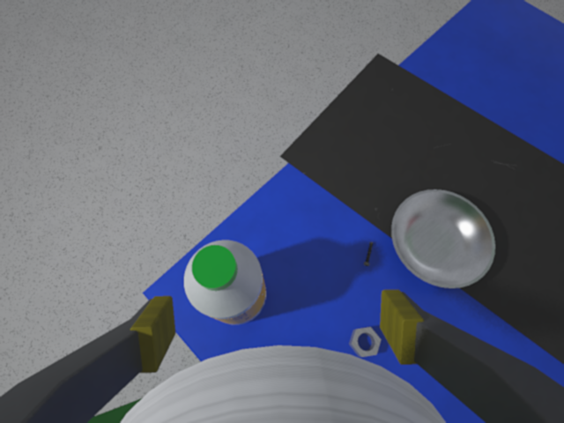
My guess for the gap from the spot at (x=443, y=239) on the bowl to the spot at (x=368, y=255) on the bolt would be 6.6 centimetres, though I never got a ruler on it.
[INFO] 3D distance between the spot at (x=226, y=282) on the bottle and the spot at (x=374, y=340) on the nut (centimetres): 18.5
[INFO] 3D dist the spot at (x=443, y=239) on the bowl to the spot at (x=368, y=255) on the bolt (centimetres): 8.7
